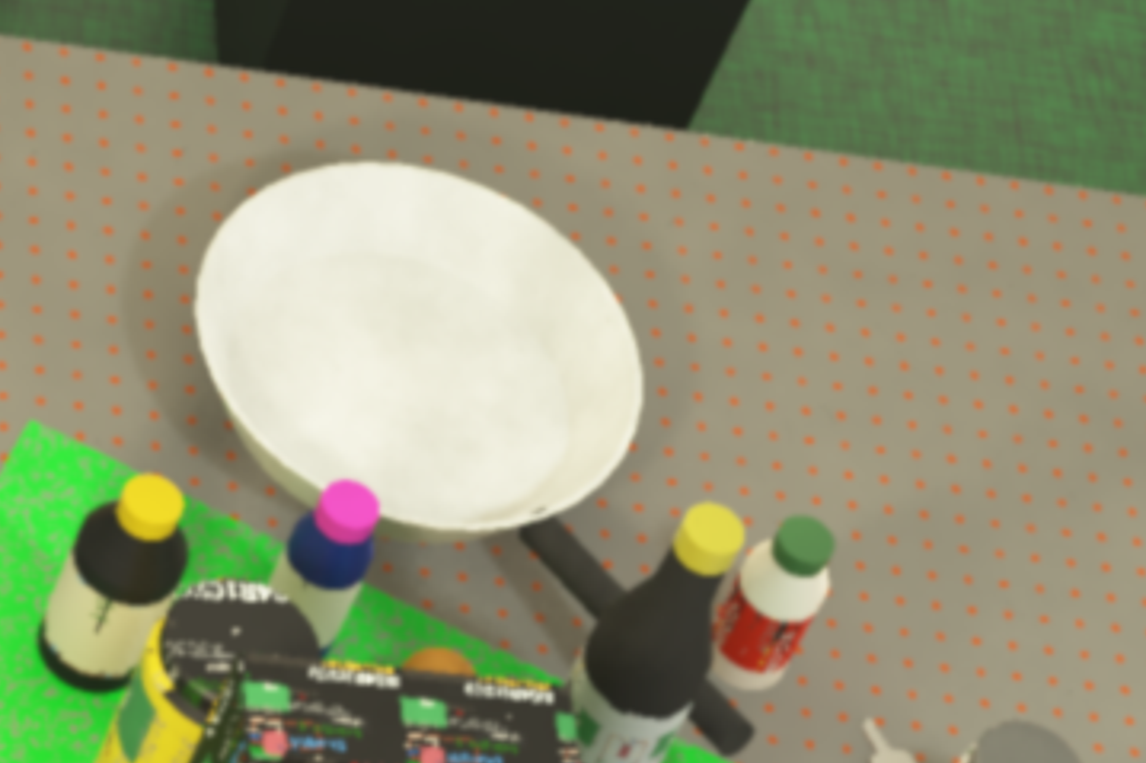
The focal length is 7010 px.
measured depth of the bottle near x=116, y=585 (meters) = 3.42
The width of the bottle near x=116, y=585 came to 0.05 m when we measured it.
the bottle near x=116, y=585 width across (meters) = 0.05
